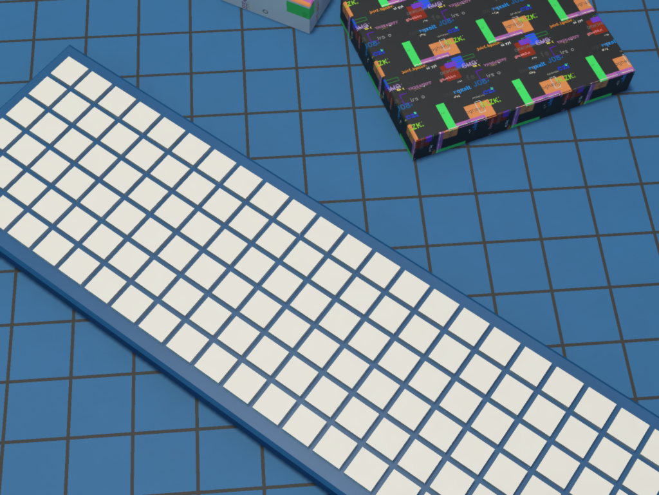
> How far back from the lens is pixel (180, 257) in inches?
22 inches
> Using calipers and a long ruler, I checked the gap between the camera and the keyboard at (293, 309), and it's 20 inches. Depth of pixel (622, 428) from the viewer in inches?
18.9 inches
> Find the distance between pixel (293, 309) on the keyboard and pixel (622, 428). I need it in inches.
6.5 inches
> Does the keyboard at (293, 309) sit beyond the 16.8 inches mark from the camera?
Yep
